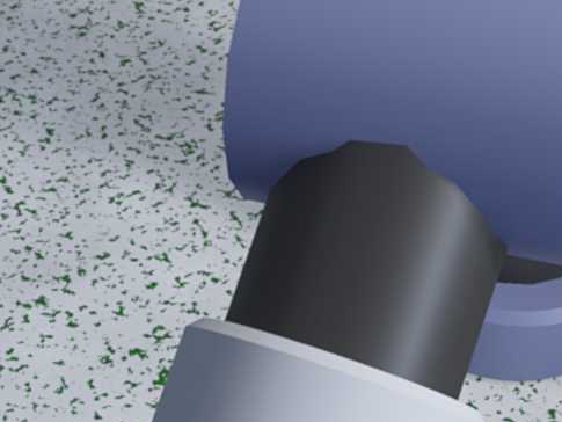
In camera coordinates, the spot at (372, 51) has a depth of 42 centimeters.
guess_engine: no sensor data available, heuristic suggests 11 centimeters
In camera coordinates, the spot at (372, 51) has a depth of 42 centimeters.
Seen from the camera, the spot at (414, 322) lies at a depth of 42 centimeters.
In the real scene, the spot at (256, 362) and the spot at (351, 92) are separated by 6 centimeters, point to point.
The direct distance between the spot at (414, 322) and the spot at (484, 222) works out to 3 centimeters.
